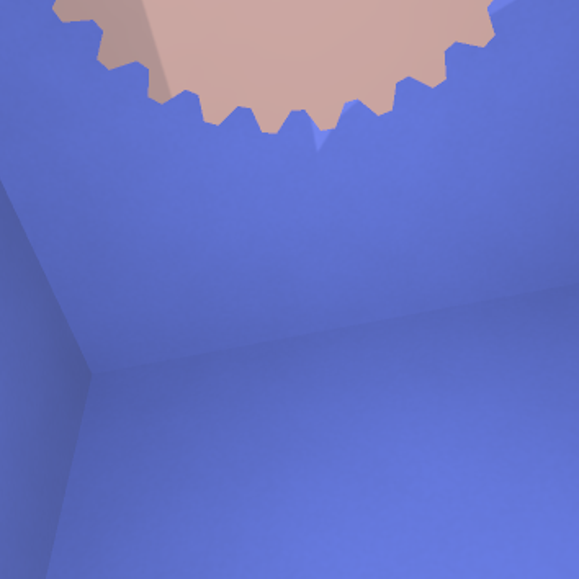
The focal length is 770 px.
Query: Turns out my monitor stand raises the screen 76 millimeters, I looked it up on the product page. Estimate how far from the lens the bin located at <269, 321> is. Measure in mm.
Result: Close to 110 millimeters.
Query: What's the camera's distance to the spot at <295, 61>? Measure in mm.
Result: Estimated at 67 millimeters.
